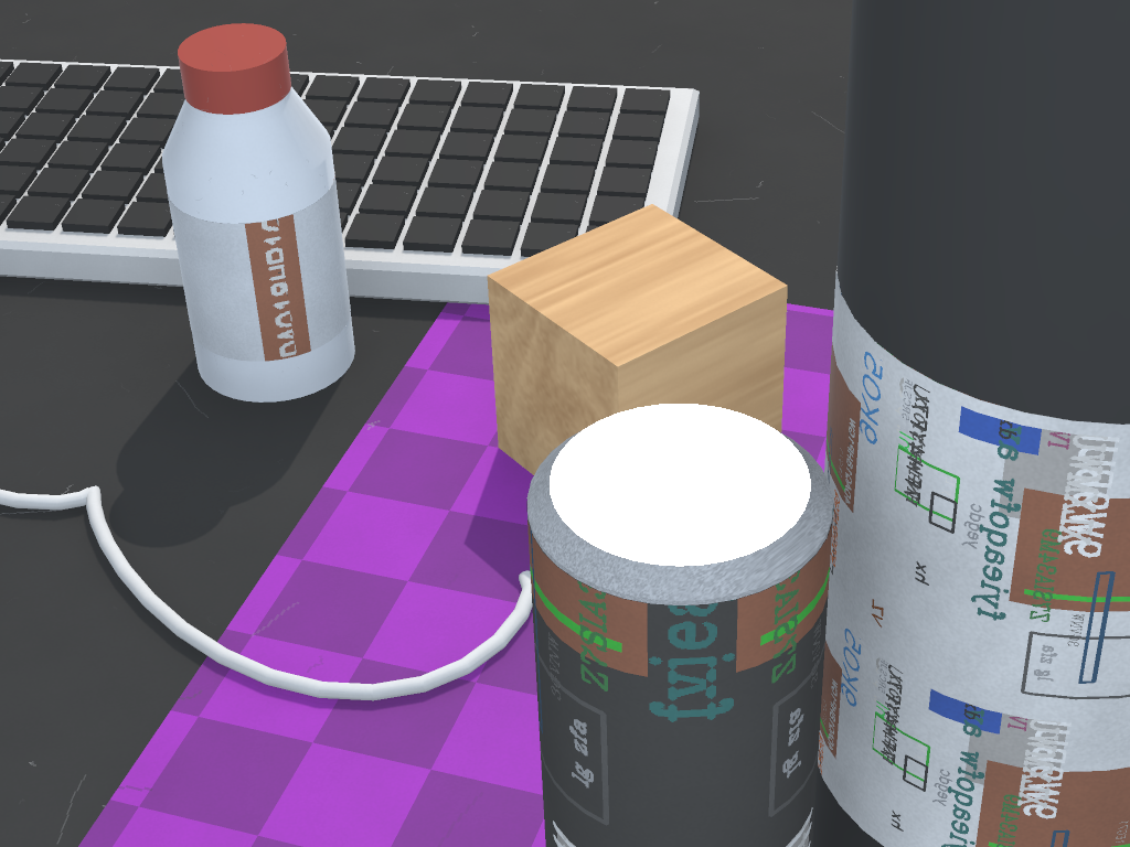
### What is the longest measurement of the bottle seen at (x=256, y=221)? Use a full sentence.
The span of the bottle seen at (x=256, y=221) along its longest direction is 111mm.

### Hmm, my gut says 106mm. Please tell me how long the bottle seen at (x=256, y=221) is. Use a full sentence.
The true length of the bottle seen at (x=256, y=221), not its pixel size, is 111mm.

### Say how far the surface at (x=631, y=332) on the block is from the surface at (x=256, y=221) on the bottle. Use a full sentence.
The surface at (x=631, y=332) on the block and the surface at (x=256, y=221) on the bottle are 118mm apart.

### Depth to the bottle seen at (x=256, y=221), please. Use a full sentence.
The bottle seen at (x=256, y=221) has a depth from the camera of 558mm.

